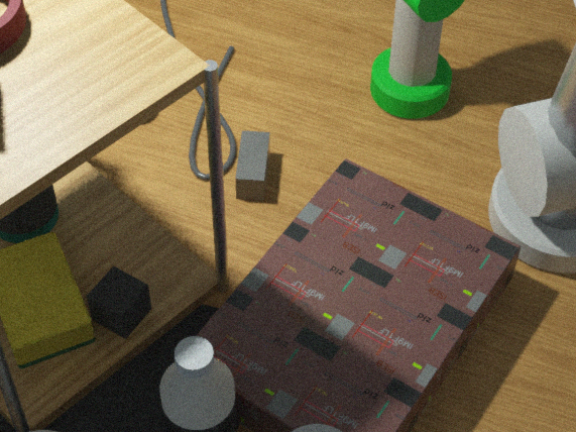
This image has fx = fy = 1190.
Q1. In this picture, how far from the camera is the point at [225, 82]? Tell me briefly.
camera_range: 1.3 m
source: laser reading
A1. Depth: 1.3 m.

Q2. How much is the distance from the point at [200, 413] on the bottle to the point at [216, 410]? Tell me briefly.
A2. I get 0.013 m.

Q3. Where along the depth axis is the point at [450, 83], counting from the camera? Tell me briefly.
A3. 1.261 m.

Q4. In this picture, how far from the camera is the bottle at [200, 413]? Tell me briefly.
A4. 0.916 m from the camera.

